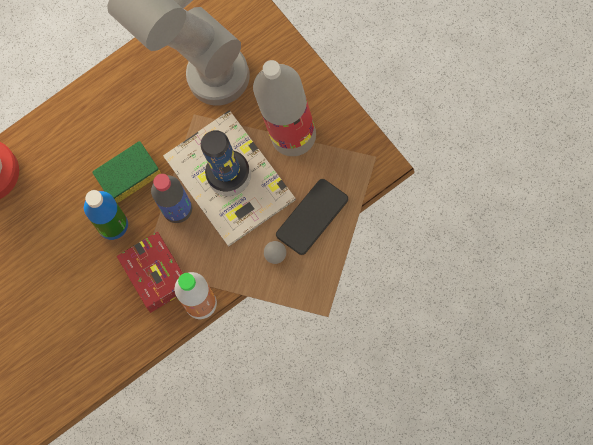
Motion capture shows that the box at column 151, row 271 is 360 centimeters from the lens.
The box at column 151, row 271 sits 360 centimeters from the camera.
